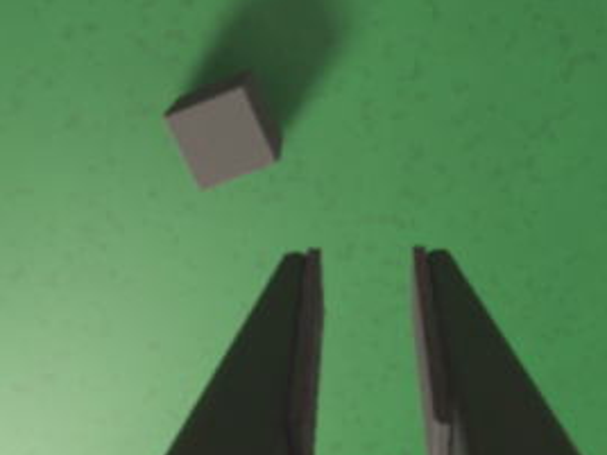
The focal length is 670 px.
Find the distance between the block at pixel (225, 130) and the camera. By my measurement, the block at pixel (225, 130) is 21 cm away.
21 cm
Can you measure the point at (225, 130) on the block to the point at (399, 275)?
9.3 cm
